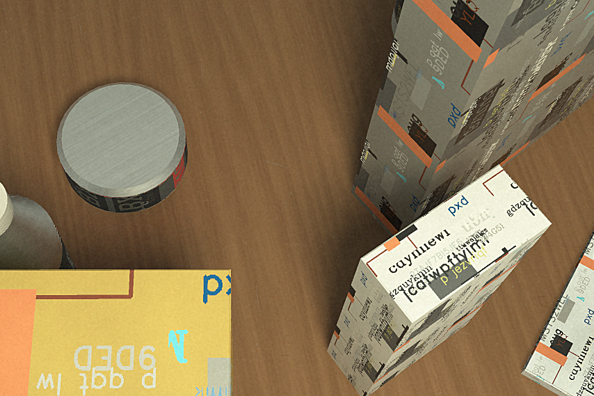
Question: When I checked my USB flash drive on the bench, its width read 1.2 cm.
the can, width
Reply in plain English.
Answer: Looks like 8.3 cm.

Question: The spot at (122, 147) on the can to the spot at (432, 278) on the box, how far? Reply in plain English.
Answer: roughly 25.6 cm

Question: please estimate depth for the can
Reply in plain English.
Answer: Around 59.9 cm.

